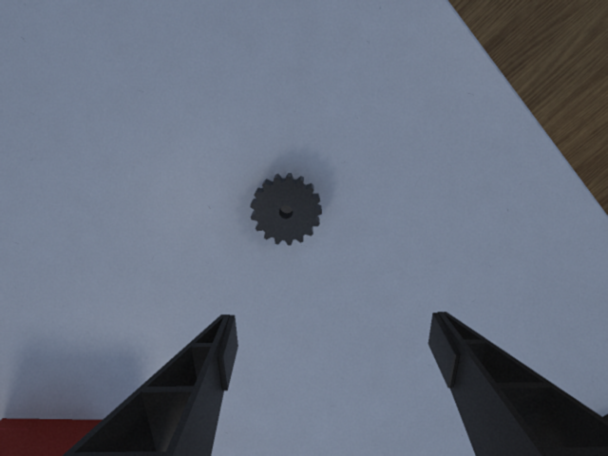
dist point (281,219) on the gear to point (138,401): 6.5 inches
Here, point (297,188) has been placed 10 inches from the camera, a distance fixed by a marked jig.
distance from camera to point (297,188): 10 inches
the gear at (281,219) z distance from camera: 10.3 inches
